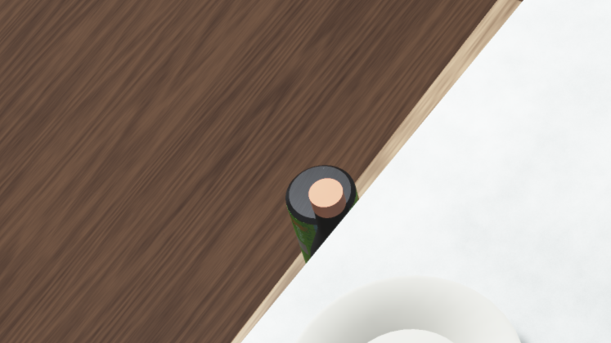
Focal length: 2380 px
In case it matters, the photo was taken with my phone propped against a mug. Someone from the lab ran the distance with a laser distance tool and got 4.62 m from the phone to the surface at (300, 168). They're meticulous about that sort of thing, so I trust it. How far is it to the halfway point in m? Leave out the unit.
2.31
